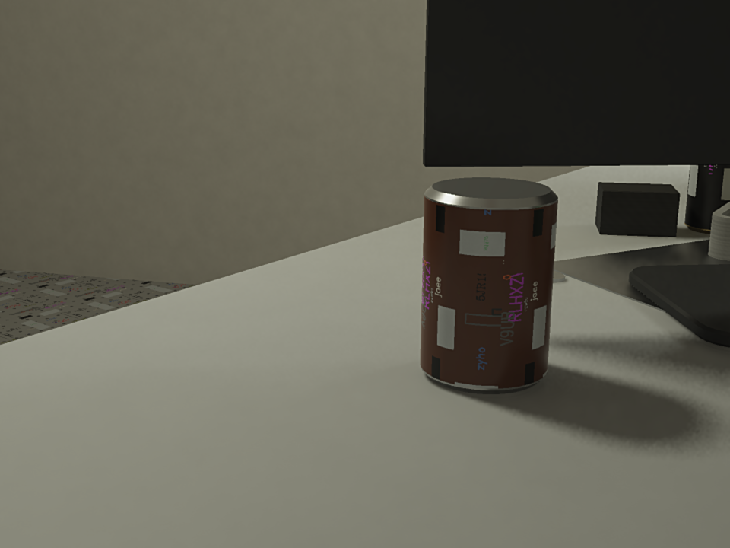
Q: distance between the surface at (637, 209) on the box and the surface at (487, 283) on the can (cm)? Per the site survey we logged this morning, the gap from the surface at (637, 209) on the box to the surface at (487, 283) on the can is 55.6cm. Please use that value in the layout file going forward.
Using the given value, 55.6cm.
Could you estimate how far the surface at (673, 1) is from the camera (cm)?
Depth: 80.7cm.
